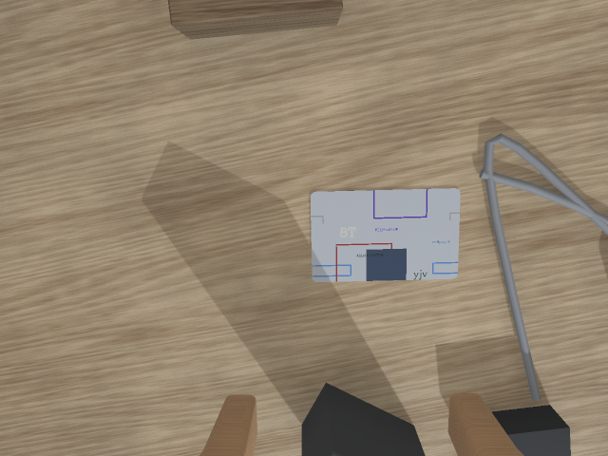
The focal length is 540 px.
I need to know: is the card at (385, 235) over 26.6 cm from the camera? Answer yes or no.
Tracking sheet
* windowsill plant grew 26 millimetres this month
Yes.
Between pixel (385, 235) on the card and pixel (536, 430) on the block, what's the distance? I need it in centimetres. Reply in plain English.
Going straight from pixel (385, 235) on the card to pixel (536, 430) on the block covers 14.3 cm.
